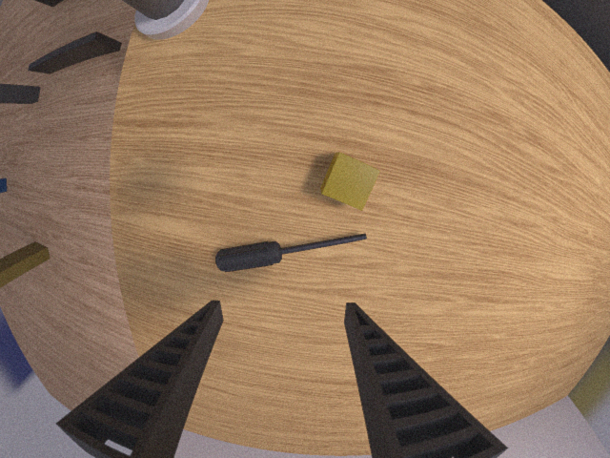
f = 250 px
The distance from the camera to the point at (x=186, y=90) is 20 cm.
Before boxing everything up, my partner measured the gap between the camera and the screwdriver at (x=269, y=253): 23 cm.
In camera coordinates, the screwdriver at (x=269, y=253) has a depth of 23 cm.
